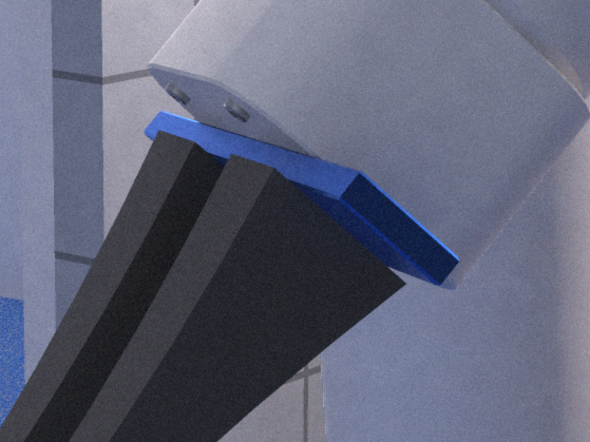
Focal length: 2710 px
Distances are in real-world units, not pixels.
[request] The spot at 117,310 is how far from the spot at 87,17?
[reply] about 31.2 centimeters
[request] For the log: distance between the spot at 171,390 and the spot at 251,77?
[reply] about 5.4 centimeters
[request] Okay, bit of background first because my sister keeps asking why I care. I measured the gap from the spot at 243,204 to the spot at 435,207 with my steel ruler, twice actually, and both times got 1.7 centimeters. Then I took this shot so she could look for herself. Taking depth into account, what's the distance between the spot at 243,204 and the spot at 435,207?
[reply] 1.7 centimeters
